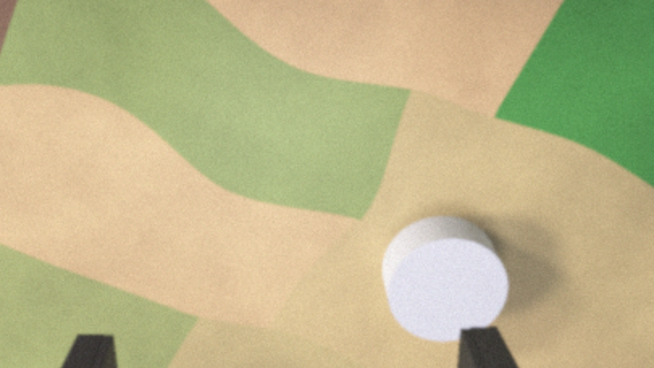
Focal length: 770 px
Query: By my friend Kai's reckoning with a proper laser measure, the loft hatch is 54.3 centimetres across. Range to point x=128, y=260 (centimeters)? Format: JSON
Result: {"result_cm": 26.6}
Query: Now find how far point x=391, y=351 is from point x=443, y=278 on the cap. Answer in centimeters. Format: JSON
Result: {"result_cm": 4.6}
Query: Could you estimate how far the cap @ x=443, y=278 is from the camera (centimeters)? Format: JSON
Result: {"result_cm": 25.5}
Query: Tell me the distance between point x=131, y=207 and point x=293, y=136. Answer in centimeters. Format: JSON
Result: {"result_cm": 6}
